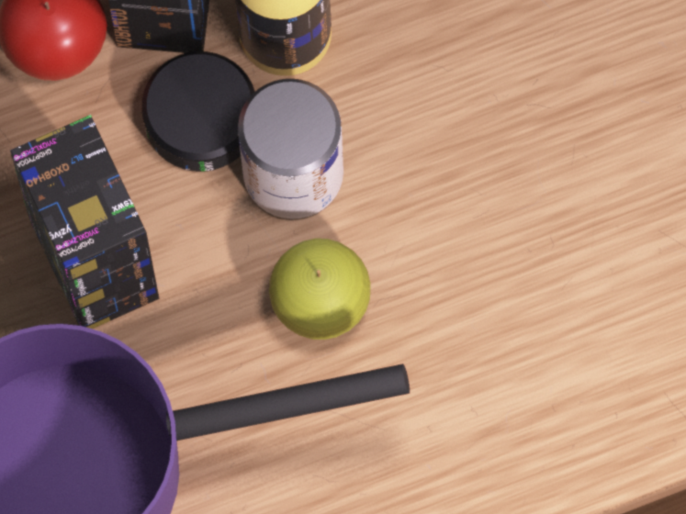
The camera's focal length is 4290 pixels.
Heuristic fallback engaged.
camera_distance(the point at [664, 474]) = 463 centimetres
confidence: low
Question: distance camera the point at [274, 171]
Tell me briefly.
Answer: 307 centimetres or so.

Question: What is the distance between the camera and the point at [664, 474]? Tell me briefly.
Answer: 311 centimetres, roughly.

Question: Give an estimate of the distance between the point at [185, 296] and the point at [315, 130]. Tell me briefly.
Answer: About 17 centimetres, straight-line.

